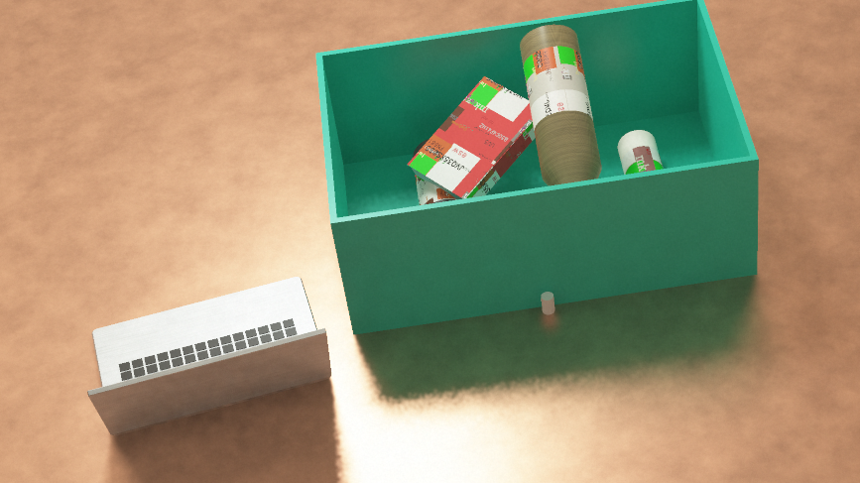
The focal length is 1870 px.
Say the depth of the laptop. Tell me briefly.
It's roughly 2.75m from the lens.
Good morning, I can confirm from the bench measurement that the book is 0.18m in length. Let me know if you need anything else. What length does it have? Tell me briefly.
0.18m.
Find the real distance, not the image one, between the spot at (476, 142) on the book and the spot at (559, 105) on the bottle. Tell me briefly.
0.16m
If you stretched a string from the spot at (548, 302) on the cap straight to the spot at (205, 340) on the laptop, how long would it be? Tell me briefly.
It comes to 0.49m.
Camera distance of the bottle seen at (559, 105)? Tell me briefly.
It's 2.61m away.
